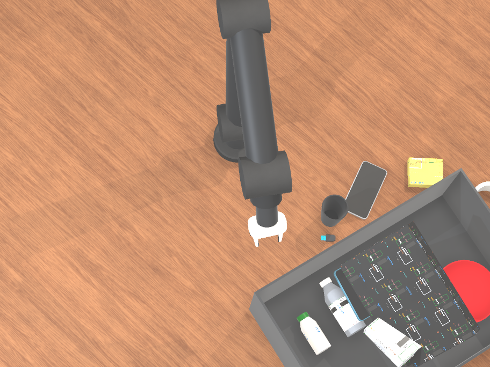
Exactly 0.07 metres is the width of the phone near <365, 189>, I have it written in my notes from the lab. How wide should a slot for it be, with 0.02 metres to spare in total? 0.09 metres
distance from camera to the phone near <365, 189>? 3.03 metres
